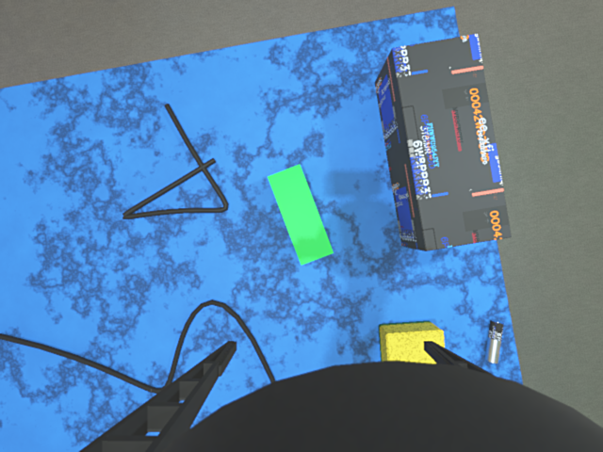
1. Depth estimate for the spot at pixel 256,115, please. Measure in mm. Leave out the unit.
372
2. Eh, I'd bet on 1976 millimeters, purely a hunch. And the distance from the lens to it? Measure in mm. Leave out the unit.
372
